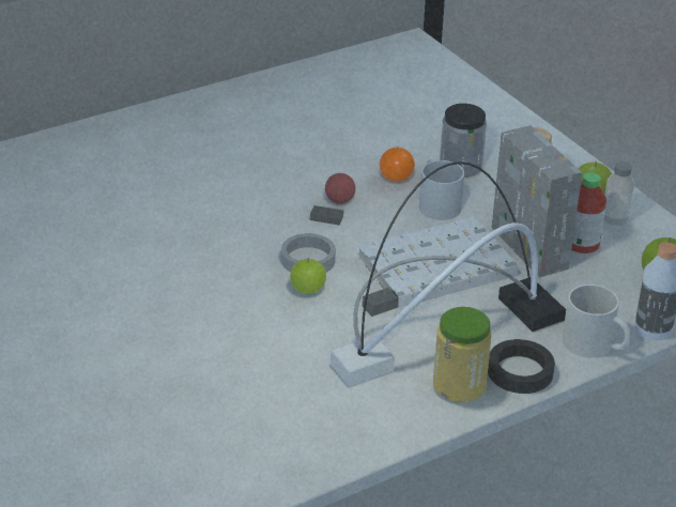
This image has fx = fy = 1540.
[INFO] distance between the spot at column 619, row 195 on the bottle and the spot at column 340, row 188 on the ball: 0.5 m.
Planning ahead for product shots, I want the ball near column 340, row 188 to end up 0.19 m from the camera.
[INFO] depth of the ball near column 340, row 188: 2.8 m.
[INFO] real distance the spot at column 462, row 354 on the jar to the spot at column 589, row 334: 0.25 m.
